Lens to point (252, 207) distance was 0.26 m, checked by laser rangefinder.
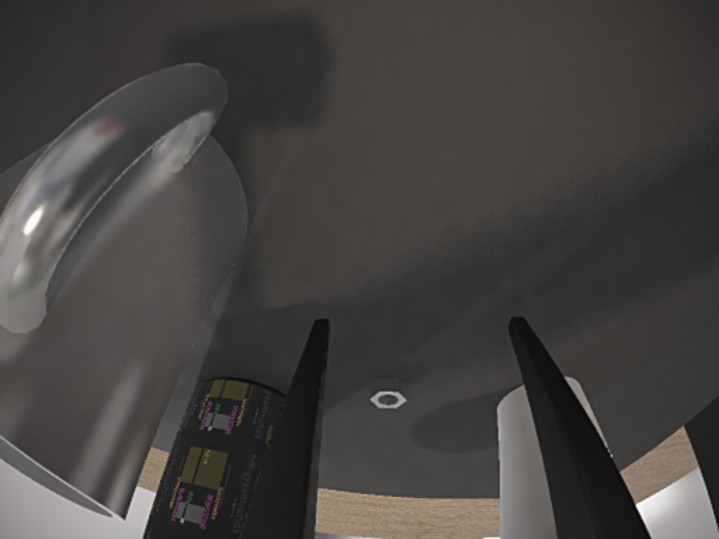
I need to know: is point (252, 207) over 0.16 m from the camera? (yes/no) yes
